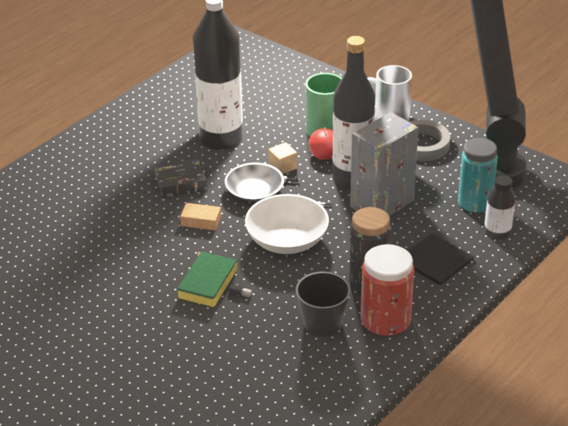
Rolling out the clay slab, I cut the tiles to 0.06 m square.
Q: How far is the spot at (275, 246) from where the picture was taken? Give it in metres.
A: ~2.25 m.
